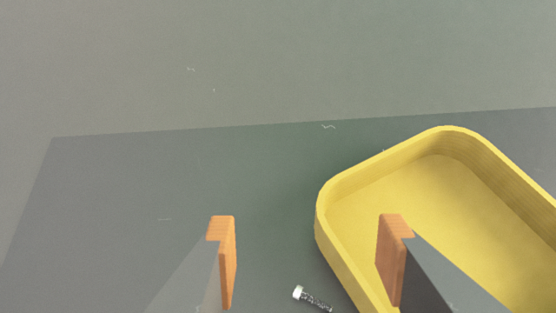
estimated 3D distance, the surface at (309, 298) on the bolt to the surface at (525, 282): 125 millimeters
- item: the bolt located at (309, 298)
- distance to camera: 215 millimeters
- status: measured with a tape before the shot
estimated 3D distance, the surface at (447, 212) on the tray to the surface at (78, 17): 401 millimeters
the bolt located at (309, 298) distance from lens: 215 millimeters
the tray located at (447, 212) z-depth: 246 millimeters
